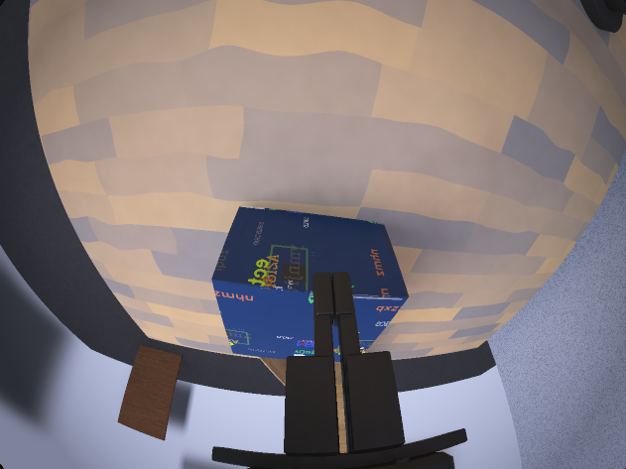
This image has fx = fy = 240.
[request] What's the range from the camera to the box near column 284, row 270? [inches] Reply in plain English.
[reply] That's 5.9 inches.
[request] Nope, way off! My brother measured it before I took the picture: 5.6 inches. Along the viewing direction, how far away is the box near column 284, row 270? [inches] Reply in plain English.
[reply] Depth: 5.6 inches.
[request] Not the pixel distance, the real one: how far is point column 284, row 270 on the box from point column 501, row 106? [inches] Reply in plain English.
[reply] It comes to 7.9 inches.
